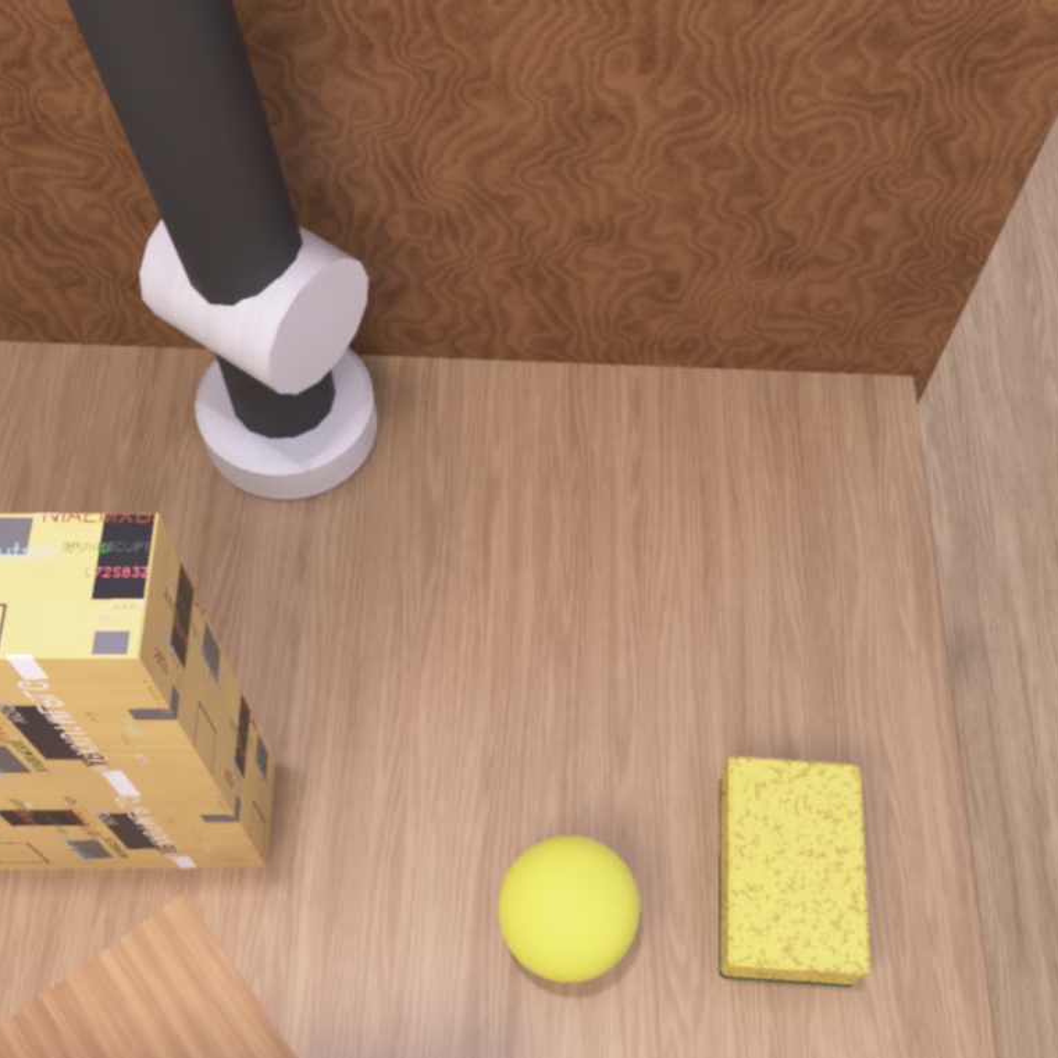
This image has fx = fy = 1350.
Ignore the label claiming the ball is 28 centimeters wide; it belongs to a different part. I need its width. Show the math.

Depth ≈ 61.9 cm
Endpoints: (517, 858), (619, 959)
Apparent size = sqrt((619 - 517)^2 + (959 - 858)^2) = 144 px
True size = depth * apparent size / focal length = 61.9 * 144 / 1350 = 6.6 cm
